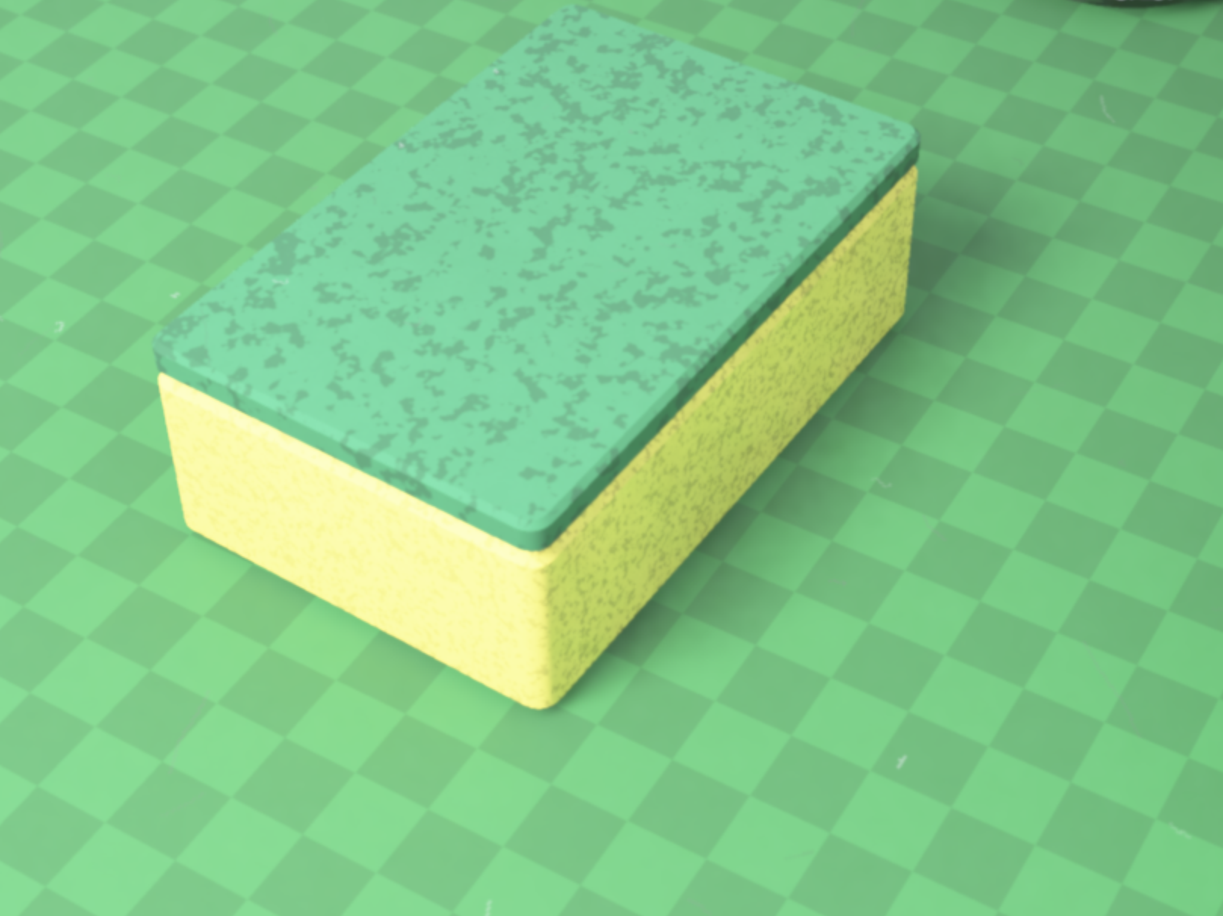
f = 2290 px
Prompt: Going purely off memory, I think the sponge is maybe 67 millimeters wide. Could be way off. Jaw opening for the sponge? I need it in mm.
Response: 77 millimeters

